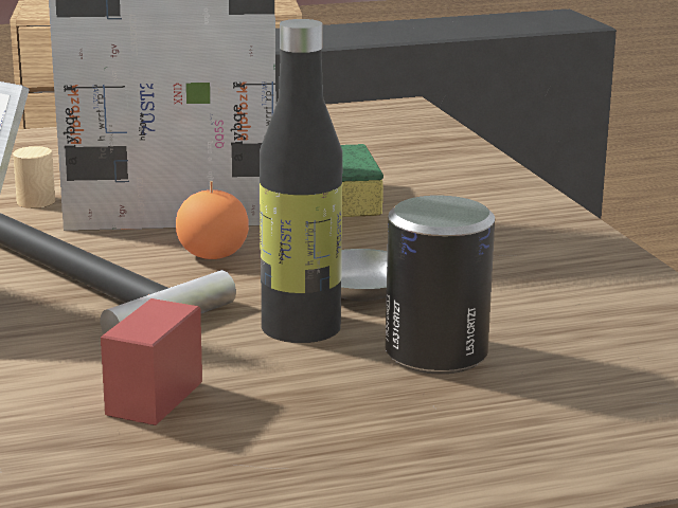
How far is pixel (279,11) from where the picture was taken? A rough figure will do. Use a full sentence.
The camera is separated from pixel (279,11) by 106 inches.

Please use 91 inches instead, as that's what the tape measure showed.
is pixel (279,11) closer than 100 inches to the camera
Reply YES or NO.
YES.

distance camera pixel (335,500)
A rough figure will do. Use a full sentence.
The depth of pixel (335,500) is 29 inches.

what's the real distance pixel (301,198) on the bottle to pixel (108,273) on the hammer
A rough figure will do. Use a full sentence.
The Euclidean distance from pixel (301,198) on the bottle to pixel (108,273) on the hammer measures 6 inches.

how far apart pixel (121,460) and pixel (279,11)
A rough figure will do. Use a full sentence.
As the crow flies, pixel (121,460) to pixel (279,11) is 64 inches.

